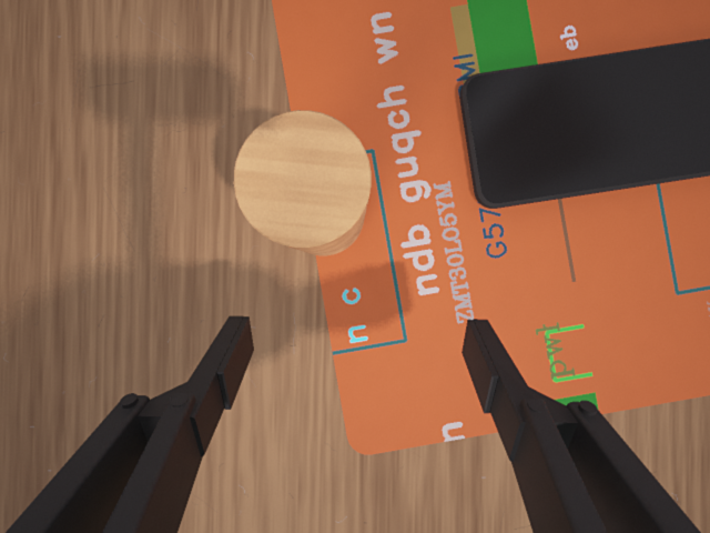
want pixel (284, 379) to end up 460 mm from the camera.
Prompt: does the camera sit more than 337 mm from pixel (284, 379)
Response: no

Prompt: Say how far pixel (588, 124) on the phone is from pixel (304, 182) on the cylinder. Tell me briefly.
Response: 177 mm

